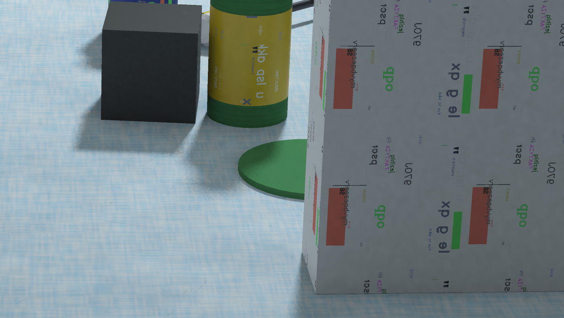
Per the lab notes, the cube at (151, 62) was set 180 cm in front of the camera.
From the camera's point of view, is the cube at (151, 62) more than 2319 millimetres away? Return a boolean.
false
